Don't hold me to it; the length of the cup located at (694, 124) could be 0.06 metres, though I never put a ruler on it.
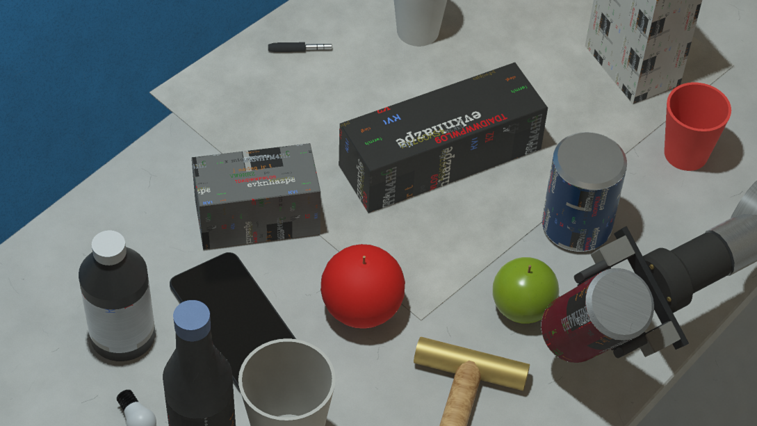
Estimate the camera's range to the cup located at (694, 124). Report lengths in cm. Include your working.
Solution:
Physical size ≈ 9.3 cm
Edge pixels: (670, 163), (709, 85)
Size in pixels = √((709 − 670)² + (163 − 85)²) = 87 px
Focal length ≈ 1710 px
Distance from the camera = focal length × physical size ÷ size in pixels = 1710 × 9.3 ÷ 87 = 182.8 cm
